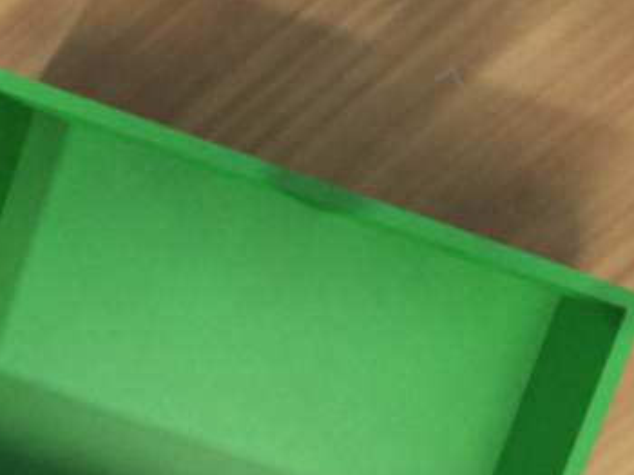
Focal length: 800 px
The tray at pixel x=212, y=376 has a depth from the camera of 193 mm.
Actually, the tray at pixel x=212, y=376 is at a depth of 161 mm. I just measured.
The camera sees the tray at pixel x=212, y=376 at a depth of 161 mm.
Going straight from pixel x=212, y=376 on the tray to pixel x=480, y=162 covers 70 mm.
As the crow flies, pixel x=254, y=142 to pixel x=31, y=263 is 52 mm.
